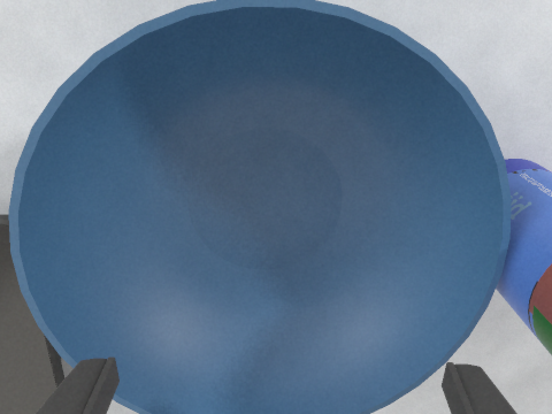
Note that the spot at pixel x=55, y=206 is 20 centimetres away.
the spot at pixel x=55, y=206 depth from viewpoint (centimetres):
20
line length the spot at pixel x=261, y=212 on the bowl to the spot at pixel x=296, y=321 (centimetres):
6.6
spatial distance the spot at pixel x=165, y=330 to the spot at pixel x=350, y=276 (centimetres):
10.2
